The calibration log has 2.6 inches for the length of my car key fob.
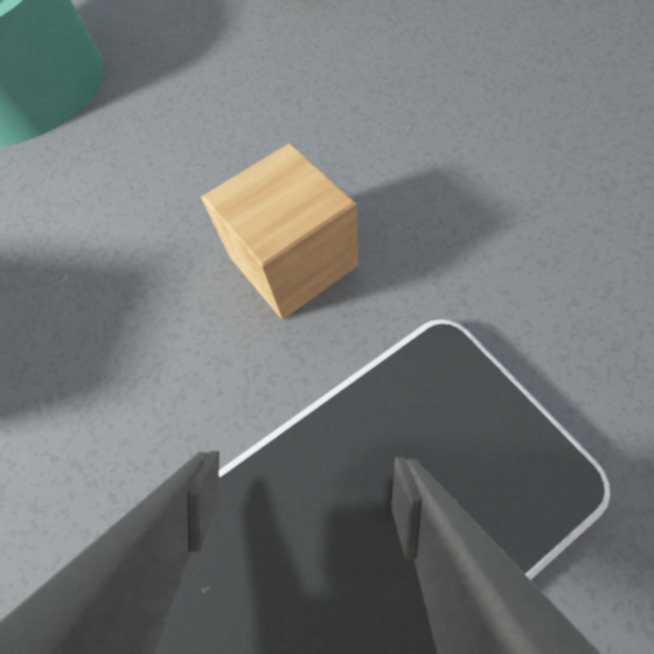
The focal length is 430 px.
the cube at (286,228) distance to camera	5.2 inches
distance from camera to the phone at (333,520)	4.8 inches
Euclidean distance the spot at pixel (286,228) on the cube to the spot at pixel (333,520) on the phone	3.4 inches
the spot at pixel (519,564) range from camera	4.5 inches
